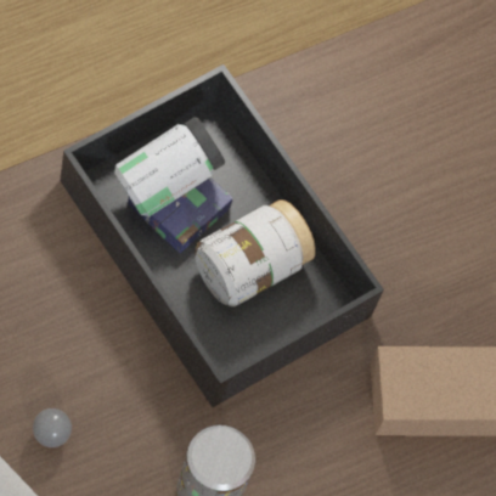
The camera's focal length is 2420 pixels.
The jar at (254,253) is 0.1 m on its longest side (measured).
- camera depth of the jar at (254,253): 2.08 m.
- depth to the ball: 2.05 m.
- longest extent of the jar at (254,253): 0.1 m.
